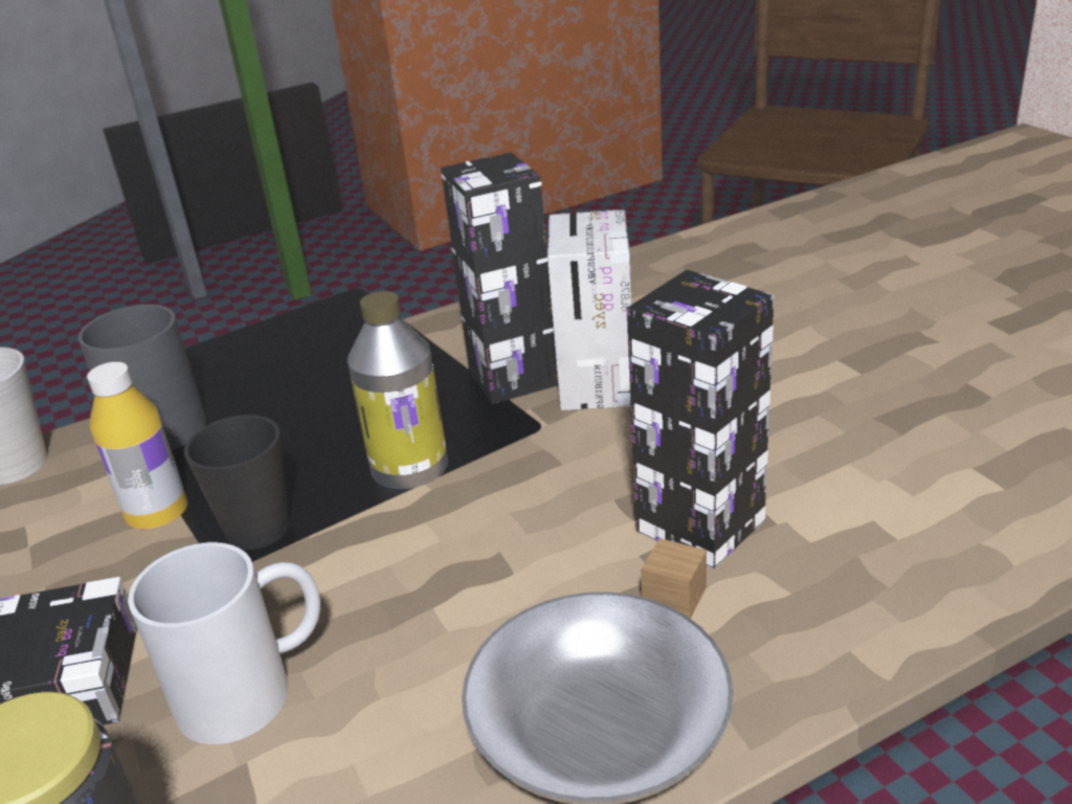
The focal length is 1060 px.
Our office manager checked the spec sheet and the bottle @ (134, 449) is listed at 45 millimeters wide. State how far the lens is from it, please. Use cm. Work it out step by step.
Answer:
Real span = 4.5 cm, as given
Edge pixels: (100, 456), (164, 433)
Span in pixels = sqrt((164 - 100)**2 + (456 - 433)**2) = 68 px
Distance from the camera = focal length * real span / span in pixels = 1060 * 4.5 / 68 = 70.1 cm
